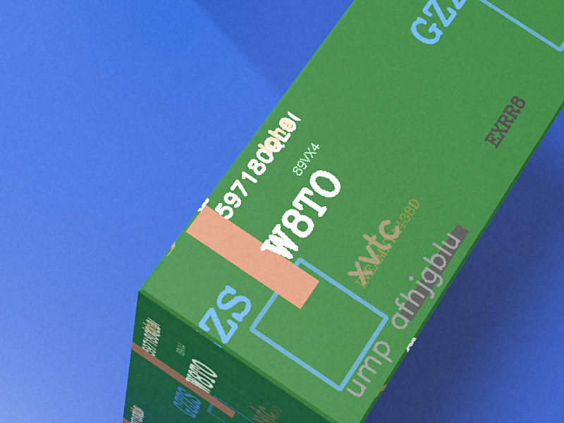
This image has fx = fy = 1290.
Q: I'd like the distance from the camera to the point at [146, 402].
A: The depth of the point at [146, 402] is 39.4 centimeters.
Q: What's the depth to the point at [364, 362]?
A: The distance from the camera to the point at [364, 362] is 29.6 centimeters.
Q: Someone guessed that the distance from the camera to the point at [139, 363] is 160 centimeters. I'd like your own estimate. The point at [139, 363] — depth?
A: The camera is separated from the point at [139, 363] by 35.6 centimeters.
